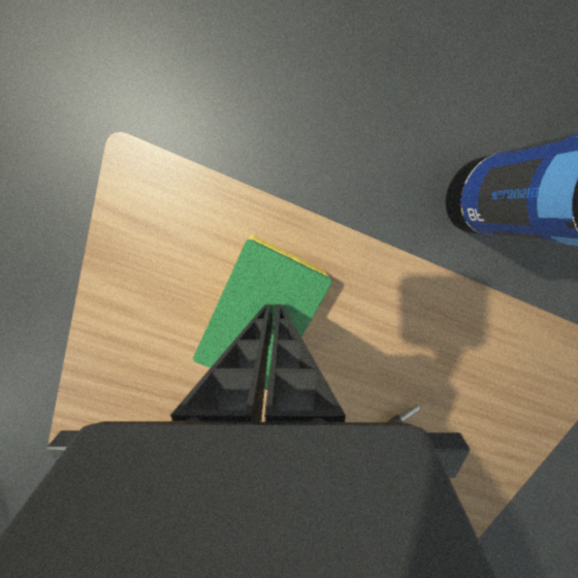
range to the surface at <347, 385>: 20.6 cm
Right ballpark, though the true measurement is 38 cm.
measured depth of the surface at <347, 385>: 38 cm
